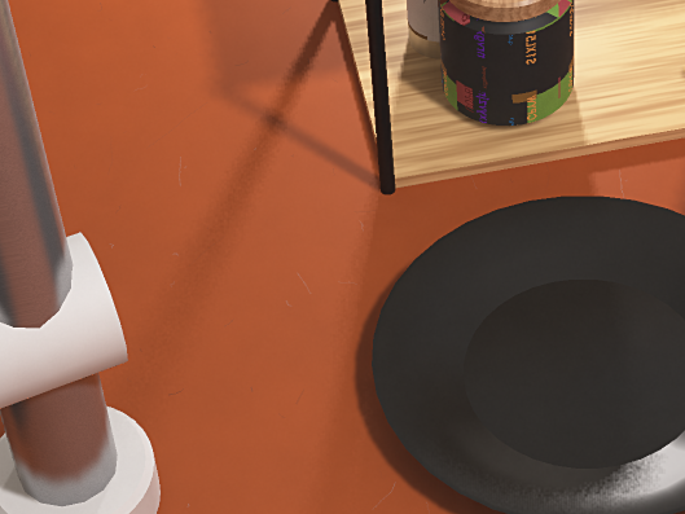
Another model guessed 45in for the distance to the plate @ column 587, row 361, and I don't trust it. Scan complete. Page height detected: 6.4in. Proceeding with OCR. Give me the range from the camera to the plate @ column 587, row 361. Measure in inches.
50.2in
